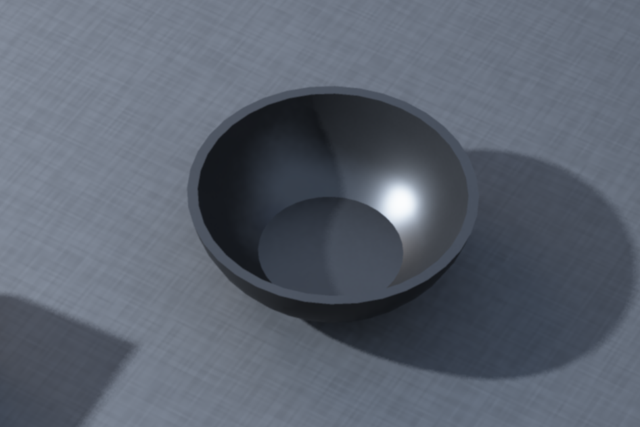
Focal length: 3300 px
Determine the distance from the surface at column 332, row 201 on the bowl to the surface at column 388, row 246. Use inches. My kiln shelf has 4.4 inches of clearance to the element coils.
0.9 inches
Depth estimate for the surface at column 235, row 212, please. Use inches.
37.7 inches
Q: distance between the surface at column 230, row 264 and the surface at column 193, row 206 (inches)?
0.9 inches
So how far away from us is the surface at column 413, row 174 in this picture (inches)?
38 inches
